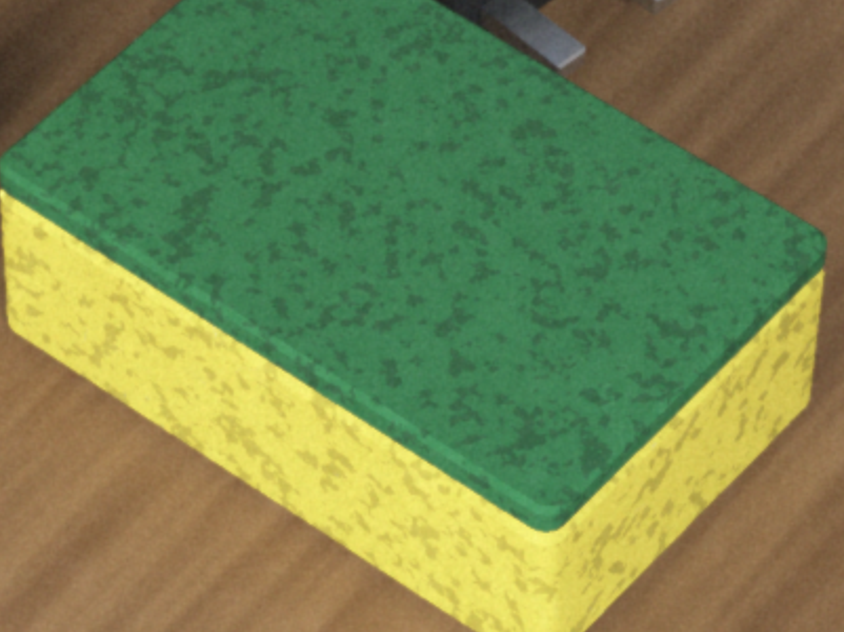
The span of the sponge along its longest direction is 11.5 cm.
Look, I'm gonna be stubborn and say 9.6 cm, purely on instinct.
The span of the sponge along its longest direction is 11.5 cm.
